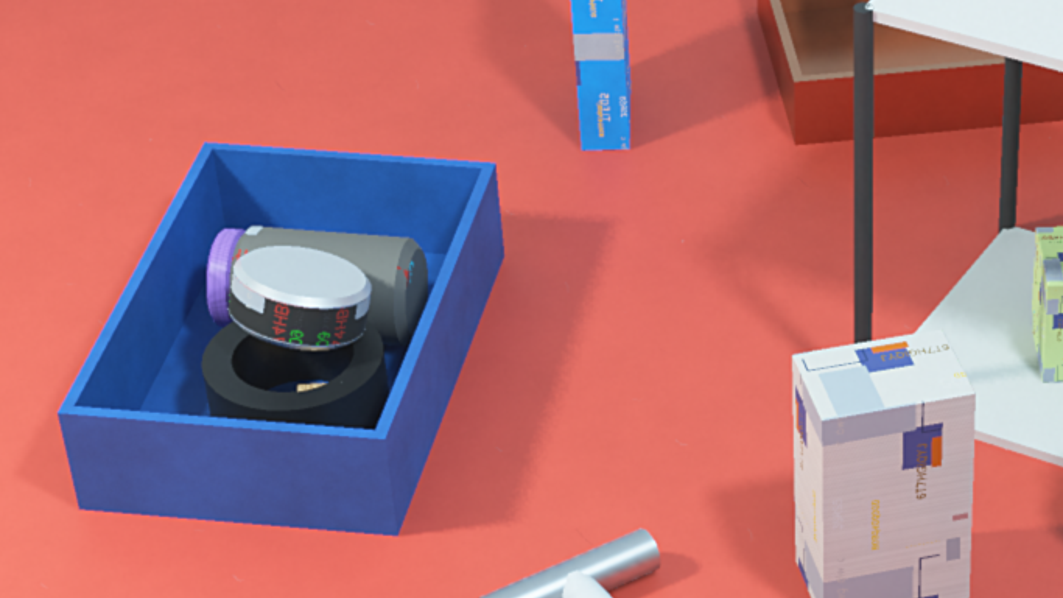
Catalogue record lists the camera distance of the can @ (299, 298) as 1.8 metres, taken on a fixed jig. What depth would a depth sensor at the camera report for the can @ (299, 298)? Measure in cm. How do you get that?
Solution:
Distance ≈ 180.0 cm (from the question)
Answer: 180.0 cm
